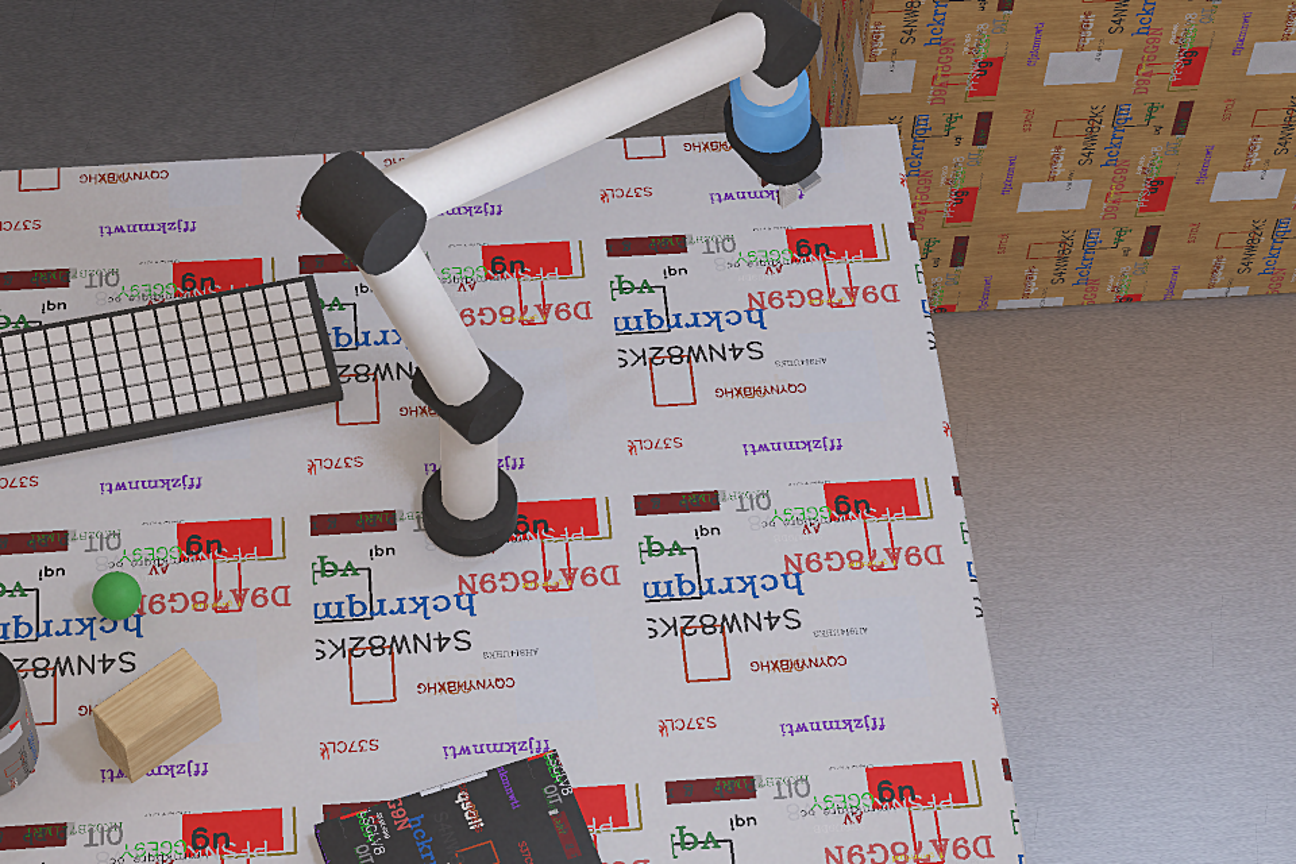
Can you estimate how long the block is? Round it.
0.1 metres.
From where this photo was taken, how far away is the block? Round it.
2.5 metres.
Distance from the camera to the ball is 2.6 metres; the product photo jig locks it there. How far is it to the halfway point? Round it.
1.3 metres.
